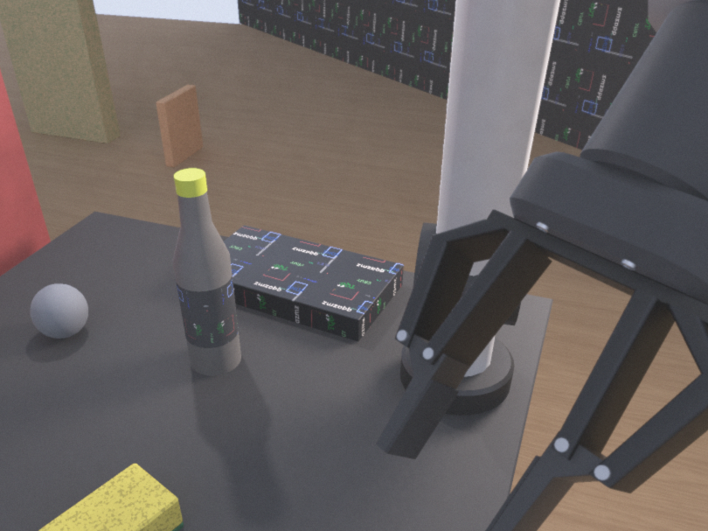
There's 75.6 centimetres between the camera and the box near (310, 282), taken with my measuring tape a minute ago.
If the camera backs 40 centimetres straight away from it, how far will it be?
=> Going by the figure you gave, it's 115.6 centimetres.
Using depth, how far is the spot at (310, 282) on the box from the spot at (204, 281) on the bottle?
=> It comes to 17.8 centimetres.
